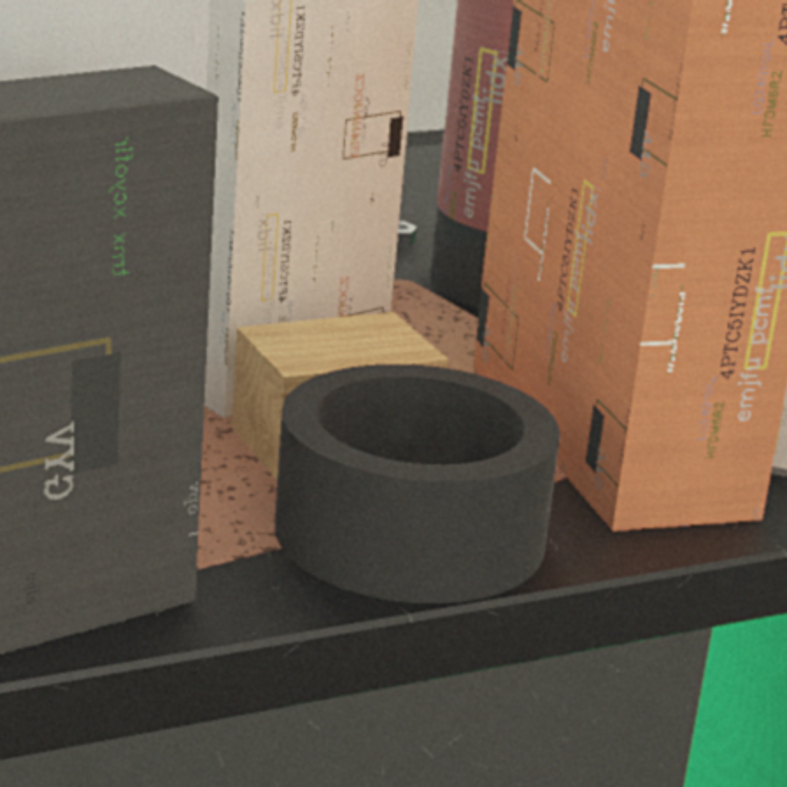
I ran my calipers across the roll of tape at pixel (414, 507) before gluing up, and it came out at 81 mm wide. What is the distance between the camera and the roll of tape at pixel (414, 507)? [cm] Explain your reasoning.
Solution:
Physical size ≈ 8.1 cm, as given
Edges: (277, 474), (551, 492)
Apparent size = √((551 - 277)² + (492 - 474)²) = 275 px
Focal length ≈ 1880 px
Distance from the camera = focal length × physical size / apparent size = 1880 × 8.1 / 275 = 55.4 cm
